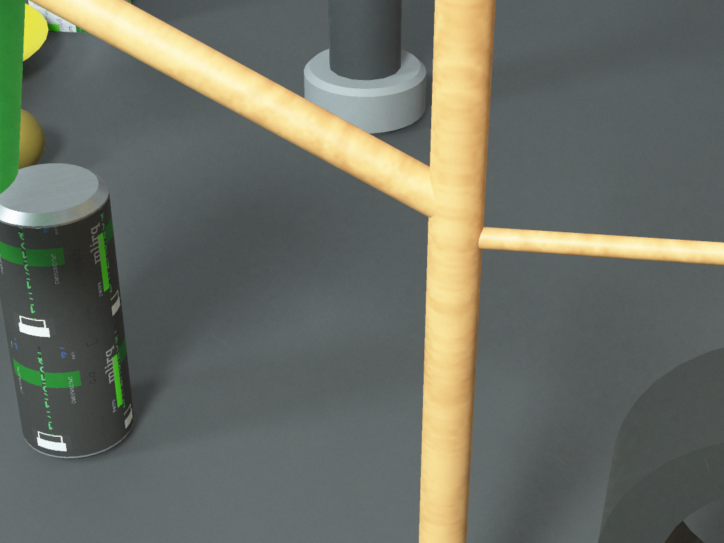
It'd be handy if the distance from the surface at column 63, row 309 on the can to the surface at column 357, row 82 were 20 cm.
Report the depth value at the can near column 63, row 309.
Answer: Approx. 61.1 cm
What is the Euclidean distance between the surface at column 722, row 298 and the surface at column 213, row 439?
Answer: Approx. 30 cm
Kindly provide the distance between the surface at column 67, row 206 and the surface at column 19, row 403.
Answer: Approx. 11.3 cm
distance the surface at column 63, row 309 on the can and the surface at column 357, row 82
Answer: Approx. 37.8 cm
